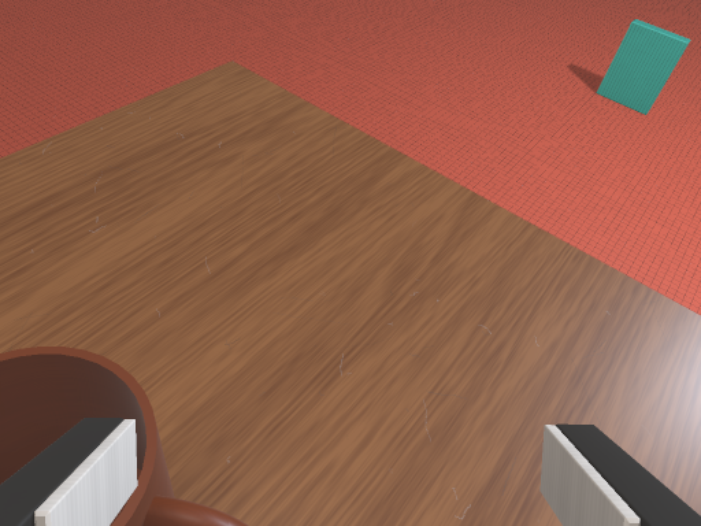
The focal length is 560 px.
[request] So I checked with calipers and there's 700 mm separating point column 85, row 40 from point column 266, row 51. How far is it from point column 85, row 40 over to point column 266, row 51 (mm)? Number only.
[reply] 700
